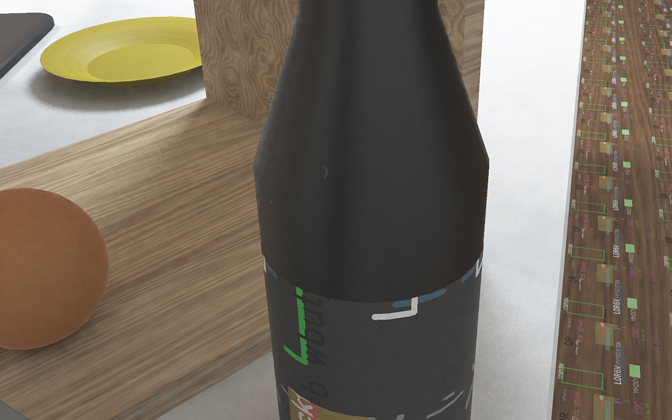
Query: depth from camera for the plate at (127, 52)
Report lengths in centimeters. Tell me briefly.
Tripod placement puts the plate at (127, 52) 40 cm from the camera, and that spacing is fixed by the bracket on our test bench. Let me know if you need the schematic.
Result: According to the information above, 40 cm.
